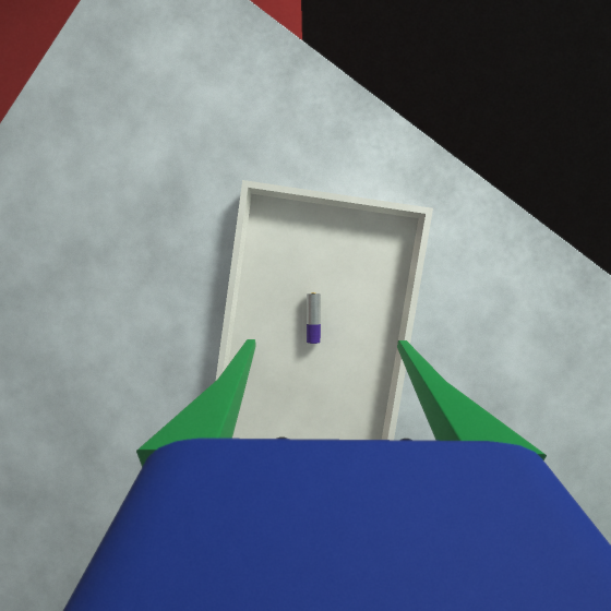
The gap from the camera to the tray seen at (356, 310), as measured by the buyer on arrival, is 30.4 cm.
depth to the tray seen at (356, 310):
30.4 cm
